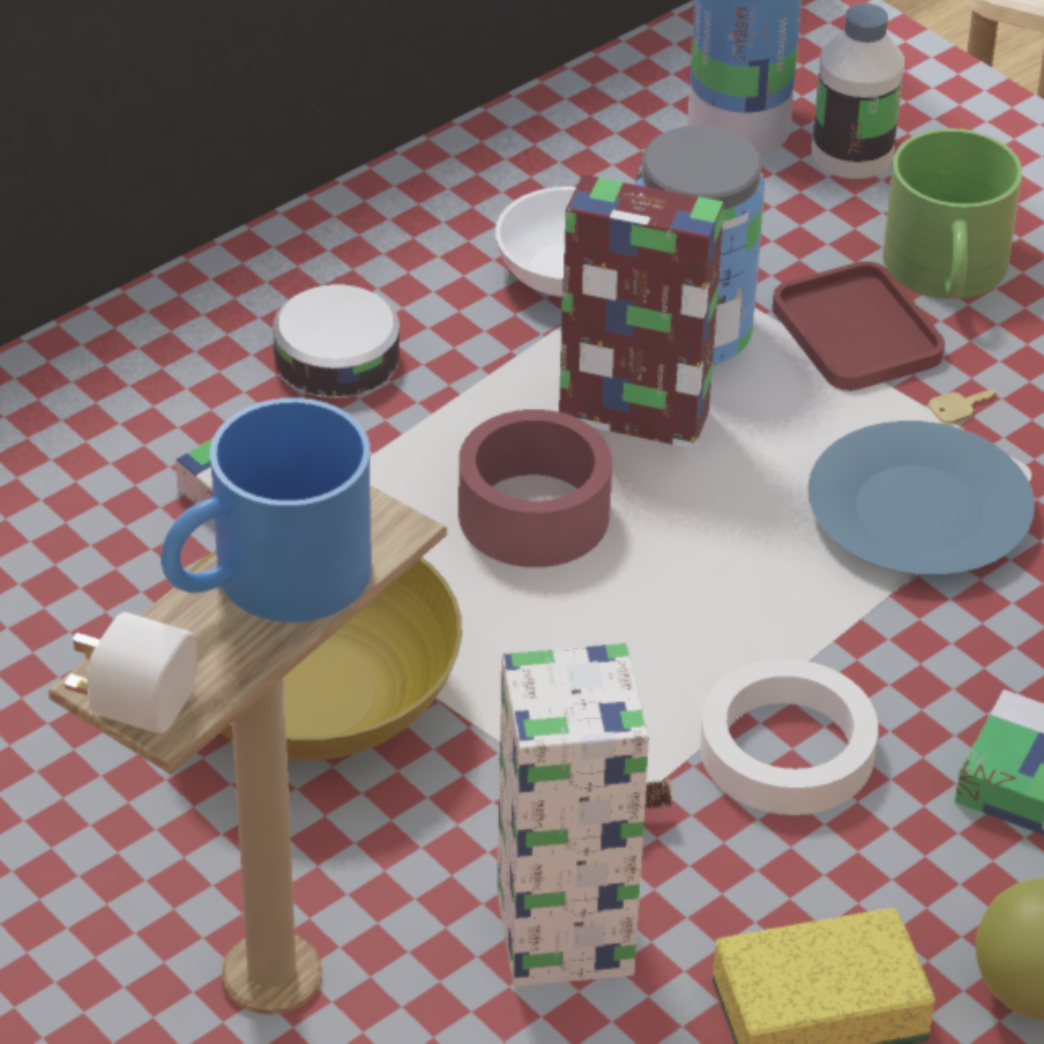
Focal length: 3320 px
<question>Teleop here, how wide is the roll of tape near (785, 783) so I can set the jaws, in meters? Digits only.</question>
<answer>0.1</answer>
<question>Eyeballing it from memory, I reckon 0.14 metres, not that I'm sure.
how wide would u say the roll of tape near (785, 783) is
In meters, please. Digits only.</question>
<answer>0.1</answer>
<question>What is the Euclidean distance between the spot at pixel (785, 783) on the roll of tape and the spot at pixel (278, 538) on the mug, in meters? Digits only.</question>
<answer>0.45</answer>
